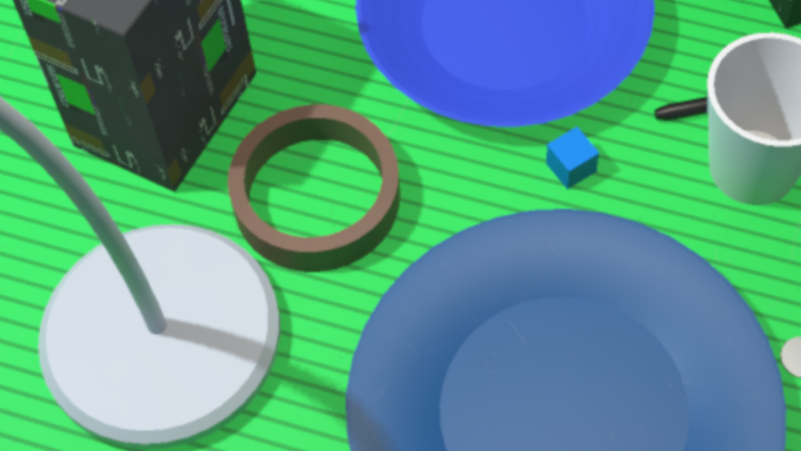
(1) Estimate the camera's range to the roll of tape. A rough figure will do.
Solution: Around 90 cm.
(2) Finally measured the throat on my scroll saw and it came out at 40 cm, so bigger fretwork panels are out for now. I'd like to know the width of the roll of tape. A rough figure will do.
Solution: I'd say 9 cm.
